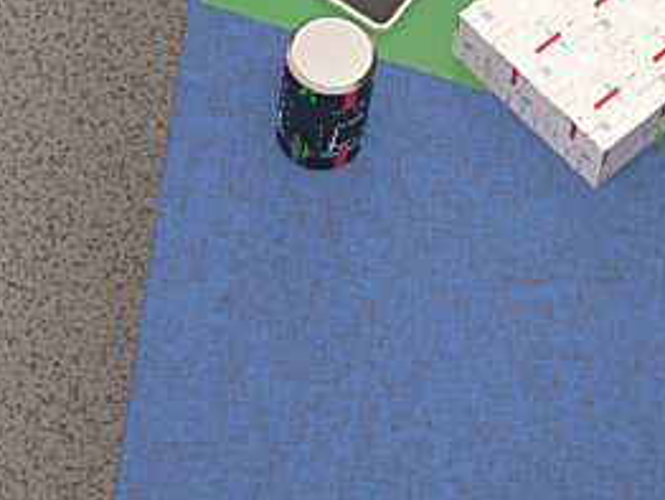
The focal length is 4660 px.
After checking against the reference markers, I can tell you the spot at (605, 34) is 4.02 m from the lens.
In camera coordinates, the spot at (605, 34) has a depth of 4.02 m.
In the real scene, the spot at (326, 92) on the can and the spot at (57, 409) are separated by 0.88 m, point to point.
